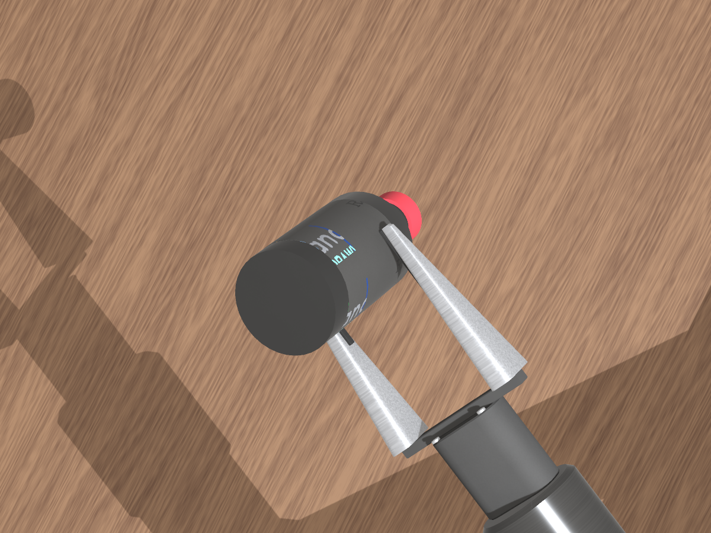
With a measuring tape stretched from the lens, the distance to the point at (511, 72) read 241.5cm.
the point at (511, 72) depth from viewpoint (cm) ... 241.5
